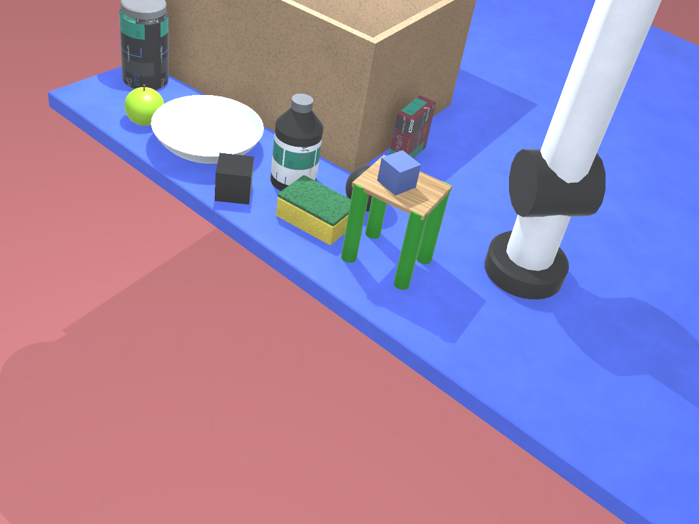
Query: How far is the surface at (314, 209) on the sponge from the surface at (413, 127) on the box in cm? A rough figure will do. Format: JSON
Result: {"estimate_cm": 23}
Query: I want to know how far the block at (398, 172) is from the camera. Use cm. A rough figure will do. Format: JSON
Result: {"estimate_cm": 104}
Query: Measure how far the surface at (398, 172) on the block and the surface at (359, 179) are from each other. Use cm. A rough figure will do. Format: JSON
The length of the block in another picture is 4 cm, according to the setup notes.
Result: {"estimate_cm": 6}
